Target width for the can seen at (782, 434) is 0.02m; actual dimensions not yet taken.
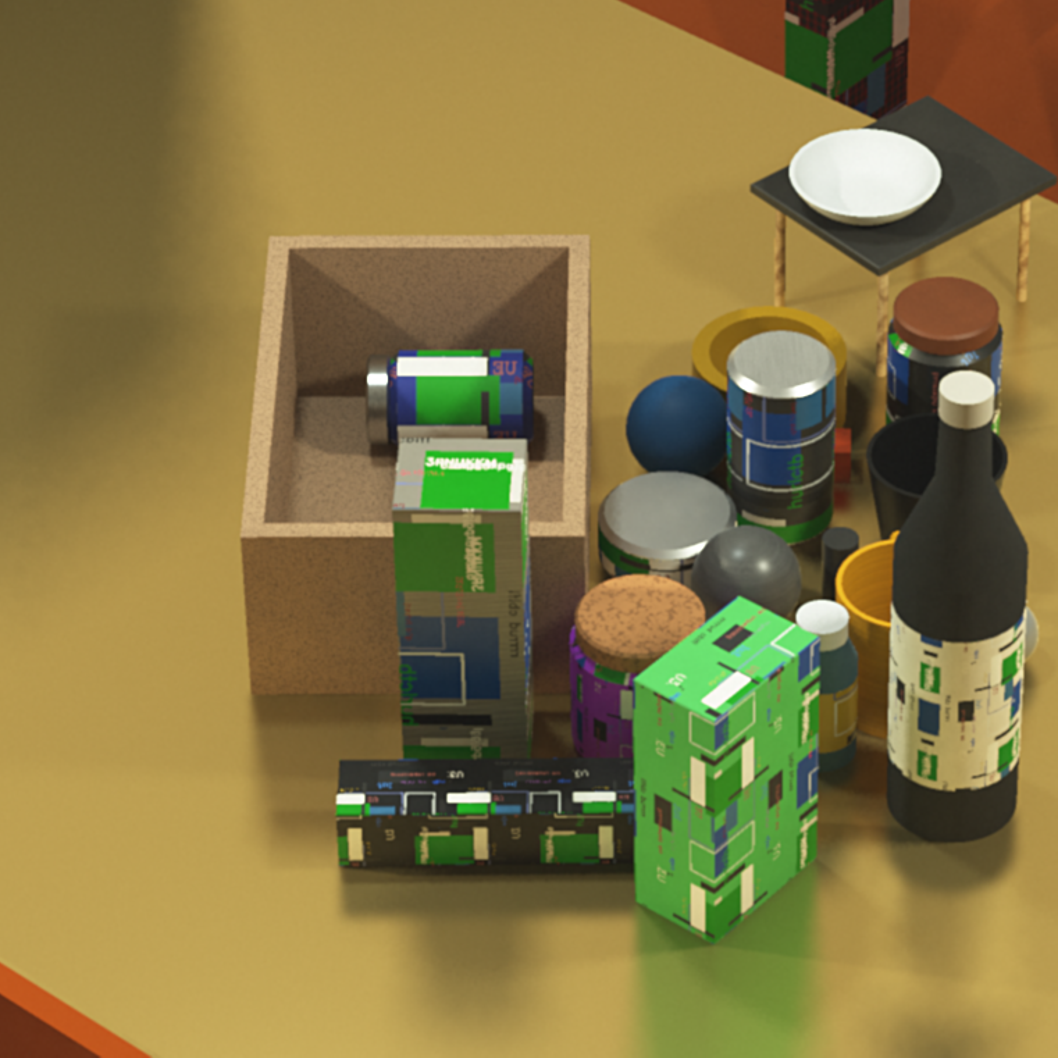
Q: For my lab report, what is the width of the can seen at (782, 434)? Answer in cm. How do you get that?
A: Distance ≈ 334.2 cm
Opposite edges: (727, 437), (833, 437)
Size in the image = 833 − 727 = 106 px
Focal length ≈ 5490 px
Real size = distance × size in the image ÷ focal length = 334.2 × 106 ÷ 5490 = 6.5 cm
